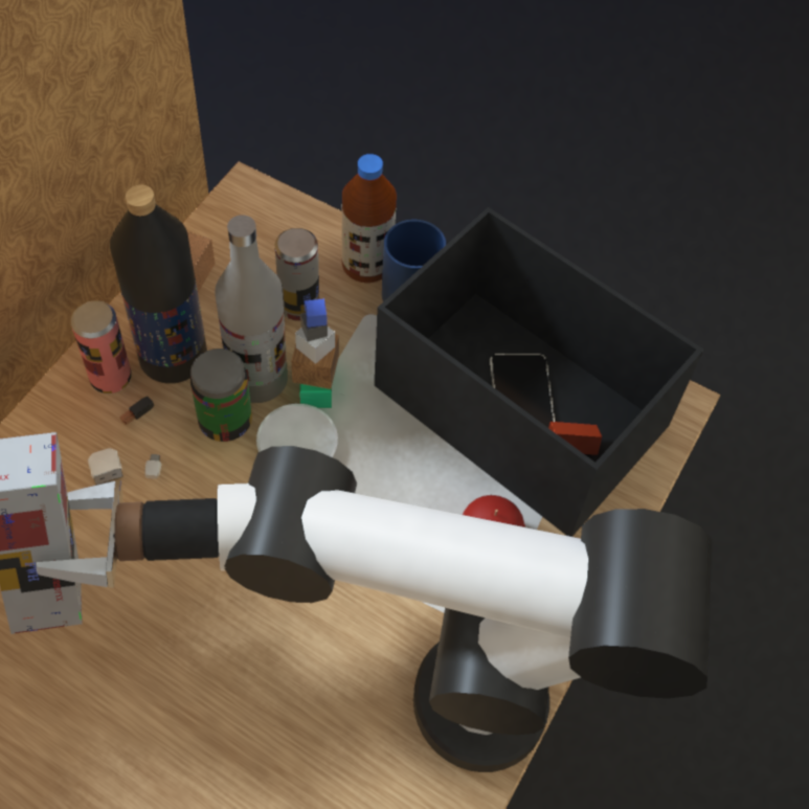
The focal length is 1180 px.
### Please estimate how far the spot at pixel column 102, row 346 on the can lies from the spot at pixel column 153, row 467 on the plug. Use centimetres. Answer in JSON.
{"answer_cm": 16}

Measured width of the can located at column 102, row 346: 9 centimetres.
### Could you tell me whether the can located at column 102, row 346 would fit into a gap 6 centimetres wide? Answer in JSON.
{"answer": false}

